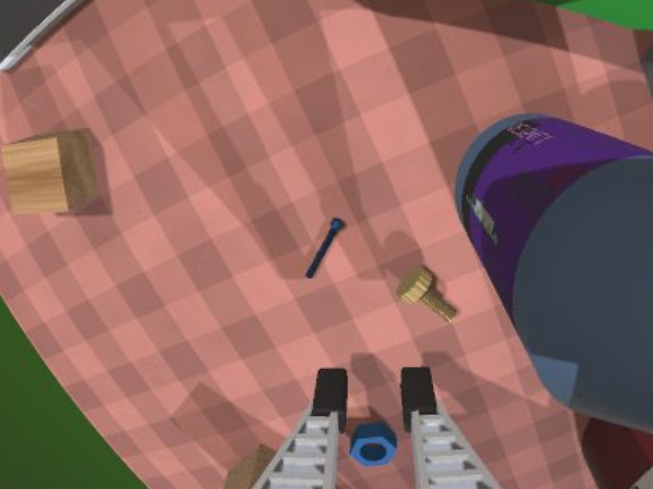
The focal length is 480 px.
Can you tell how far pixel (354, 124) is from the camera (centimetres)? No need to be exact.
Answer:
16
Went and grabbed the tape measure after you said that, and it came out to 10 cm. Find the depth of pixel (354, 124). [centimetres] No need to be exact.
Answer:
10
